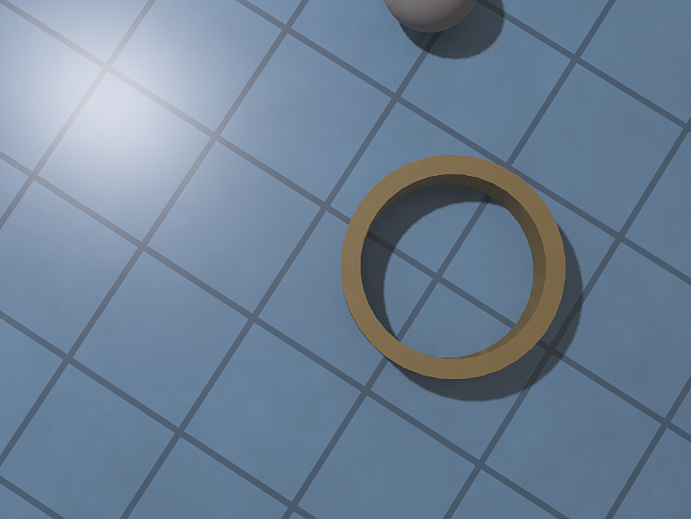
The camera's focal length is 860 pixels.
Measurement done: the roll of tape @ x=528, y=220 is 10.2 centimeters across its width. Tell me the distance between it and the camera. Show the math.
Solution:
Actual size ≈ 10.2 cm (as stated)
Opposite edges: (341, 267), (565, 267)
Apparent size = 565 - 341 = 224 px
Depth = focal length · actual size / apparent size = 860 · 10.2 / 224 = 39.2 cm
